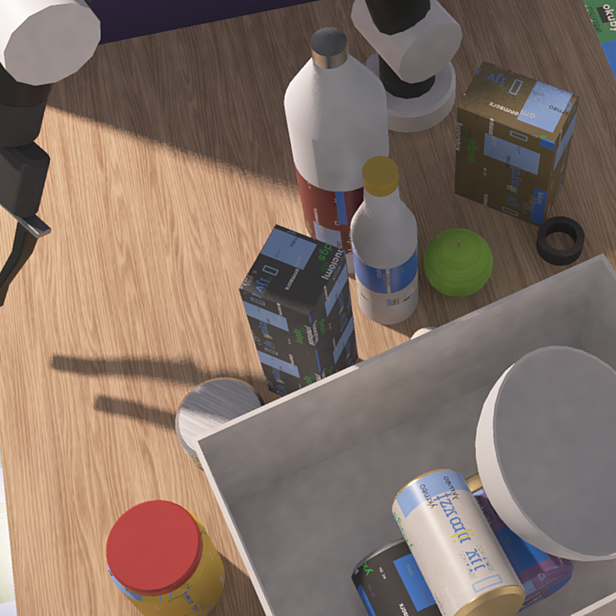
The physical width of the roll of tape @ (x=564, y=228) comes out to 4.7 centimetres.
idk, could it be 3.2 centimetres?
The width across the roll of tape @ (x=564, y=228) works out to 4.7 centimetres.
